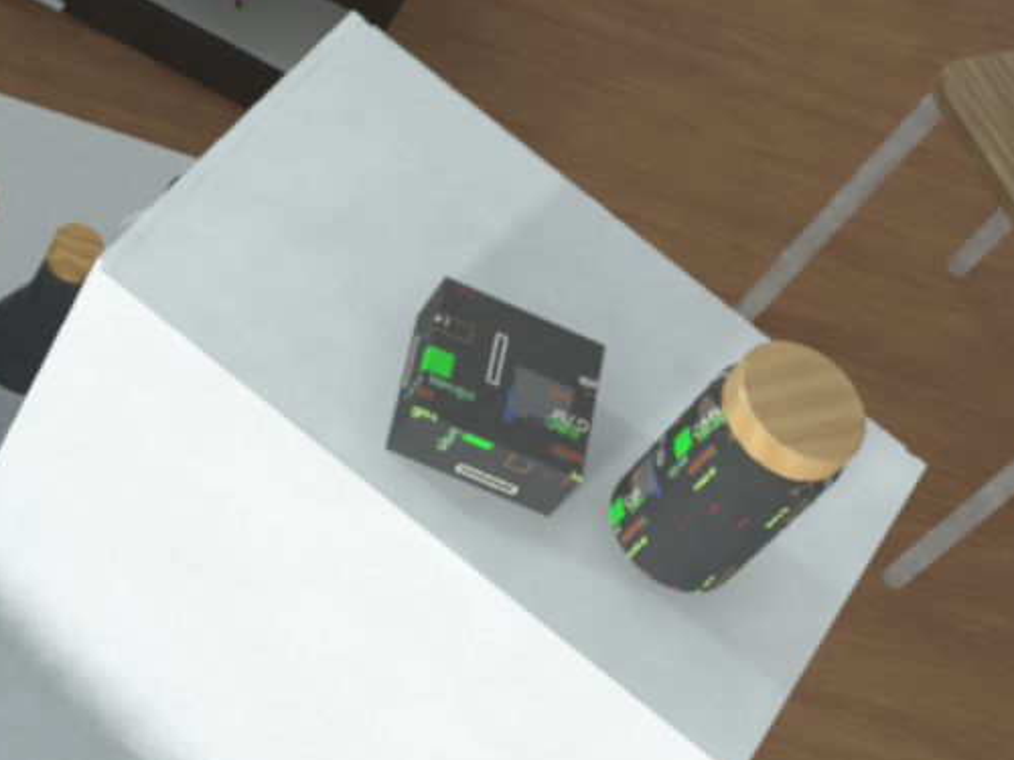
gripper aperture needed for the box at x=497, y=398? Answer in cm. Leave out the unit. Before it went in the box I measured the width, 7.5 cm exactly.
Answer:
7.5
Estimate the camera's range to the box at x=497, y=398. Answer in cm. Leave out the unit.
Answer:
90.8
